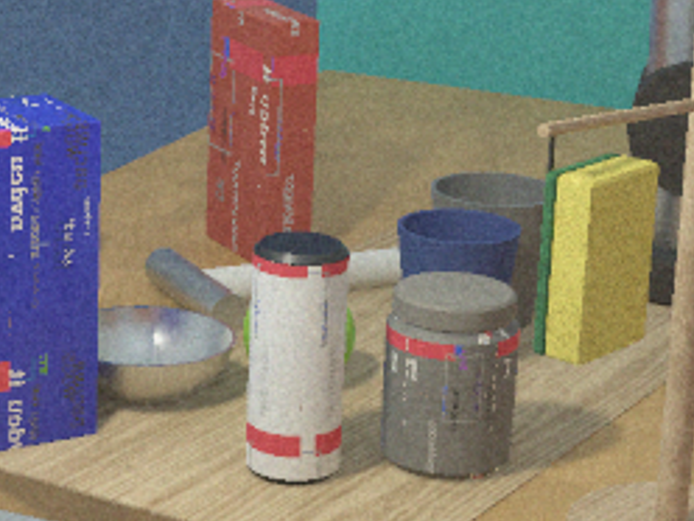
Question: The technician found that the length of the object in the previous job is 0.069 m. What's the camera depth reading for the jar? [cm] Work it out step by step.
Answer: Physical size ≈ 11.5 cm
Endpoints: (445, 478), (455, 274)
Apparent size = √((455 - 445)² + (478 - 274)²) = 204 px
Focal length ≈ 2410 px
Distance = focal length × physical size / apparent size = 2410 × 11.5 / 204 = 135.9 cm
